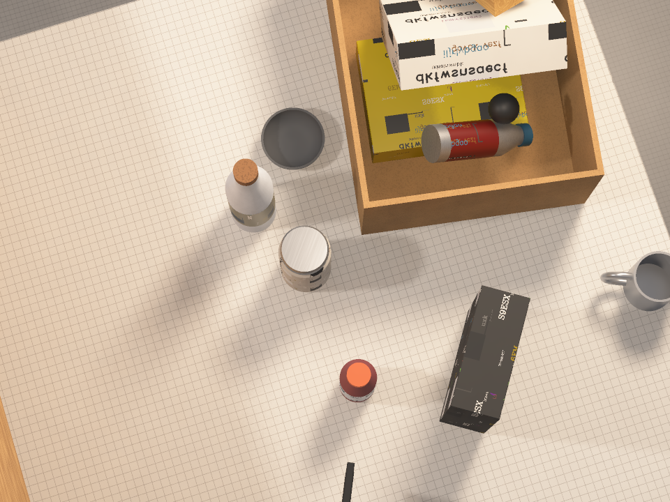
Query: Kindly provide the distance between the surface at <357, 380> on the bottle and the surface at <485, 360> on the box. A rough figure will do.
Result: About 0.2 metres.
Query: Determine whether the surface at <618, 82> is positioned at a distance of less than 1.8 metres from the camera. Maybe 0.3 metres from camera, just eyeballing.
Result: No.
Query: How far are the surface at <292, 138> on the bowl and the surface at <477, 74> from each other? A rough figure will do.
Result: About 0.3 metres.
